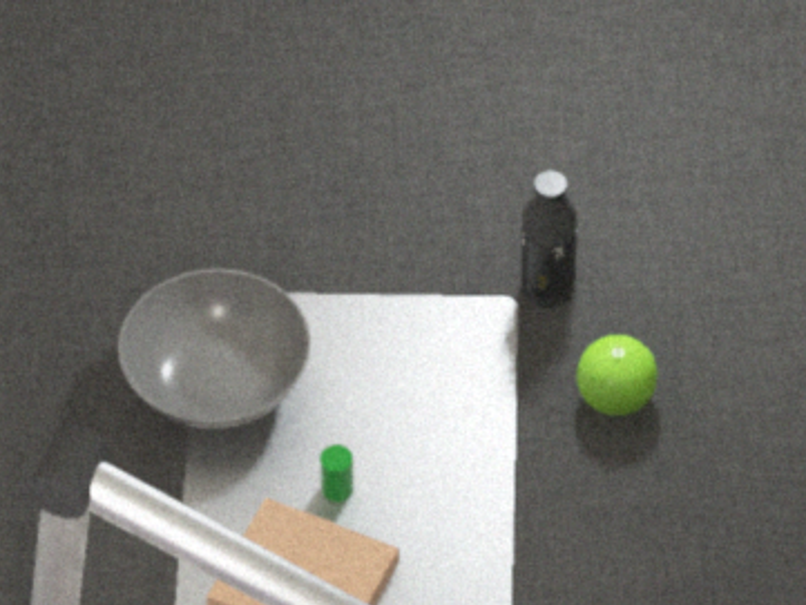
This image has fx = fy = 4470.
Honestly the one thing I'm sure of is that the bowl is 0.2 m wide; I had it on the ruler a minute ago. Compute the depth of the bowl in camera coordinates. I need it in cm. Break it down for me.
Actual size = 20.0 cm (given)
Edge pixels: (119, 349), (309, 349)
Apparent size = 309 − 119 = 190 px
Distance = focal length × actual size / apparent size = 4470 × 20.0 / 190 = 470.5 cm
